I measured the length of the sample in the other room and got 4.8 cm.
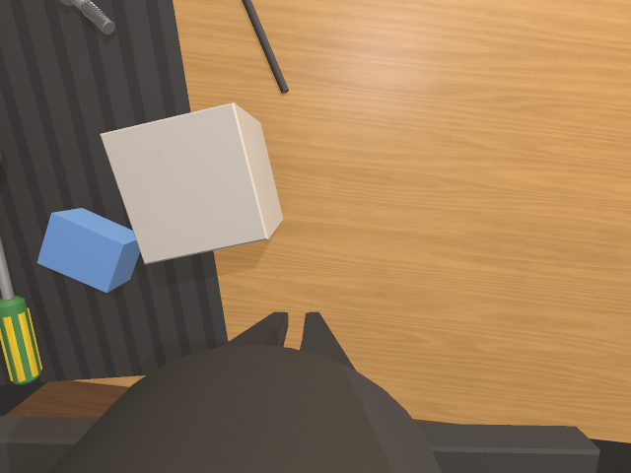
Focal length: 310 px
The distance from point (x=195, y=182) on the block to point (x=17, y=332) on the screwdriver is 18.1 cm.
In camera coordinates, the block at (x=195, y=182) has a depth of 13.4 cm.
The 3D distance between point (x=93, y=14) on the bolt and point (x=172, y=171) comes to 11 cm.
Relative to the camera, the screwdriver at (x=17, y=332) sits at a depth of 20.3 cm.
